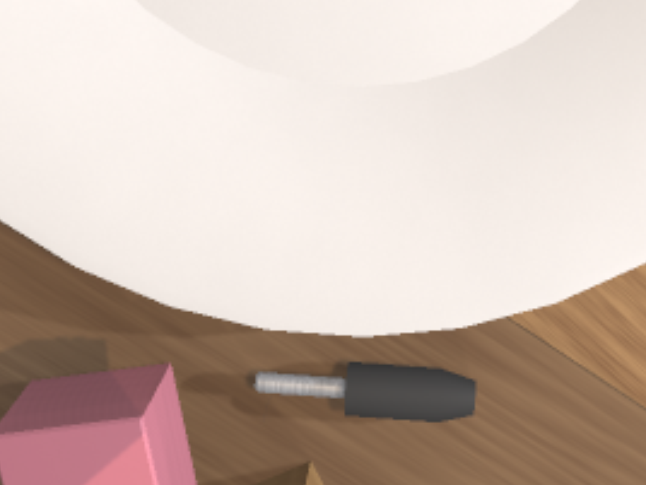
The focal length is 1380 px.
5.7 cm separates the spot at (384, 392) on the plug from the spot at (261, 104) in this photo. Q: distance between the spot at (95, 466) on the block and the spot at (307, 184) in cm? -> 6.2 cm.
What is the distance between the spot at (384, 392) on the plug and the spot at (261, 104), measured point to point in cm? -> 5.7 cm.
